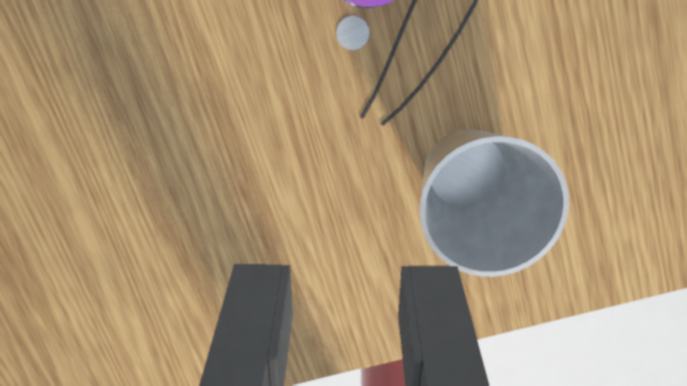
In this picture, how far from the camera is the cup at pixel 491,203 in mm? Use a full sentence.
The distance between the lens and the cup at pixel 491,203 is 423 millimetres.
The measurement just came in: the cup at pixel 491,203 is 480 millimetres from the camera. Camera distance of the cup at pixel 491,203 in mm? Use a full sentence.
The camera is separated from the cup at pixel 491,203 by 480 millimetres.
